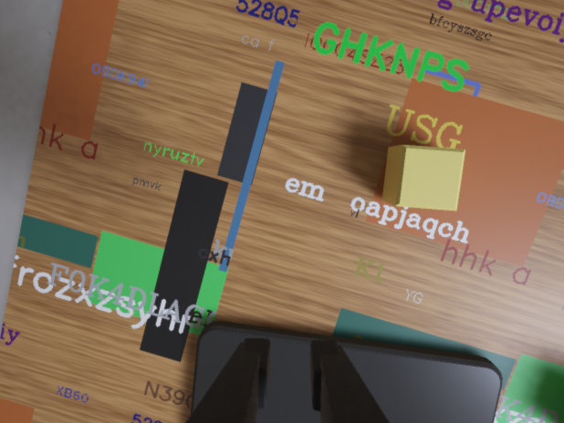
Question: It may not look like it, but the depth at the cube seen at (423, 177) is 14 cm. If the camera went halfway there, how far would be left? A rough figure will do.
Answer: 7 cm

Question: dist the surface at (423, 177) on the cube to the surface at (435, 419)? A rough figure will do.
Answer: about 12 cm

